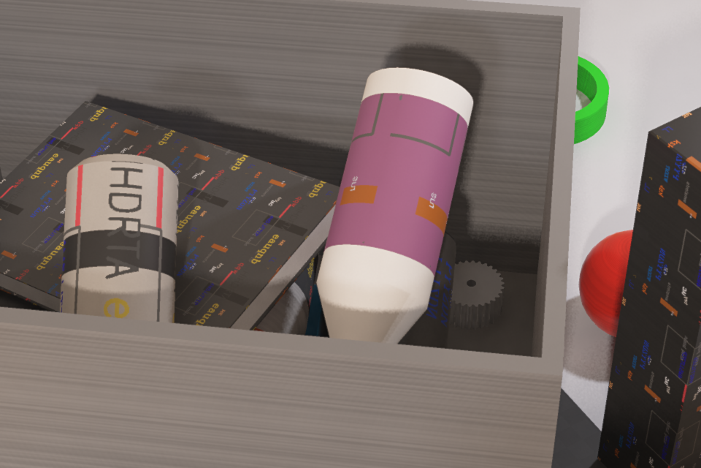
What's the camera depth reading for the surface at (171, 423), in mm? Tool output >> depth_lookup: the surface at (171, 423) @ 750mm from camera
750mm
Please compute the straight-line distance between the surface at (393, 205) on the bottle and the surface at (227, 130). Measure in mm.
approx. 247mm
